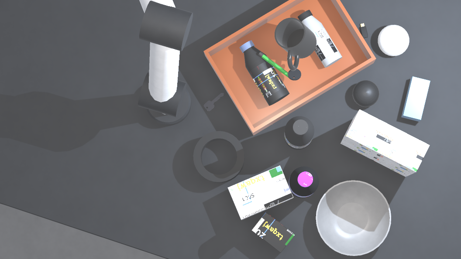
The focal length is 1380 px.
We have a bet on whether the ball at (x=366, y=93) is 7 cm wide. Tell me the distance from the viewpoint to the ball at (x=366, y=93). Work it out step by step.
Real size ≈ 5.6 cm
Opposite edges: (352, 93), (379, 93)
Size in the image = 379 − 352 = 27 px
Depth = focal length × real size ÷ size in the image = 1380 × 5.6 ÷ 27 = 286.2 cm
